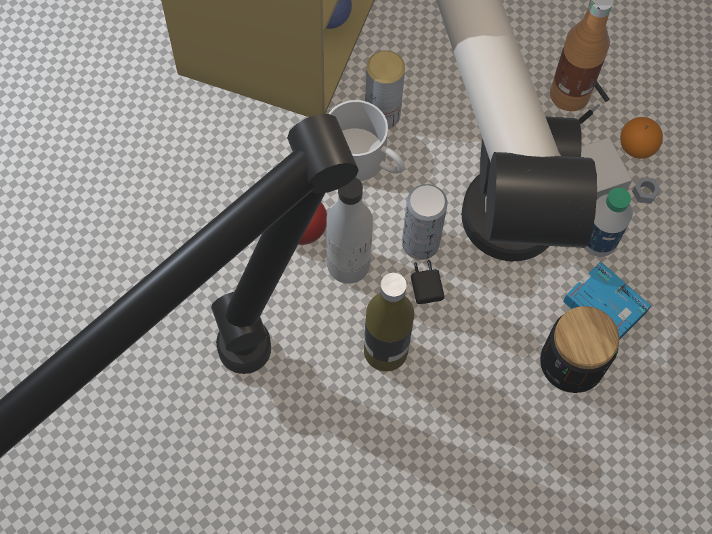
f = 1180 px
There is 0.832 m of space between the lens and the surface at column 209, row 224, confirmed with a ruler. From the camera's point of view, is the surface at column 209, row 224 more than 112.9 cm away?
no

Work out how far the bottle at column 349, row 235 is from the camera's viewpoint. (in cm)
~108.6 cm

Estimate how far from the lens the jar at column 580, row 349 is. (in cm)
~107.7 cm

